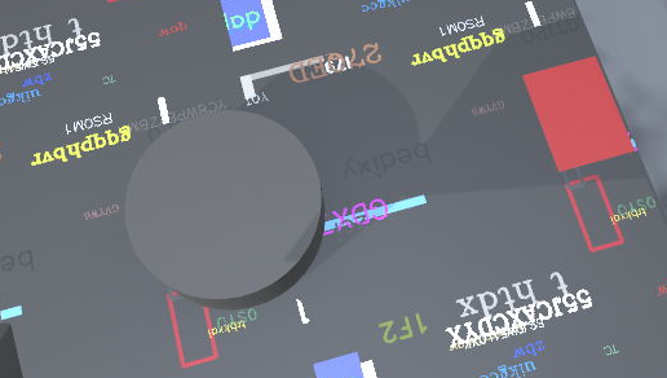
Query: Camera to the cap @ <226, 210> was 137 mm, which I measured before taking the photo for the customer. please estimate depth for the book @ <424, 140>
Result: 151 mm
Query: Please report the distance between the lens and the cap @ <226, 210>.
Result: 137 mm
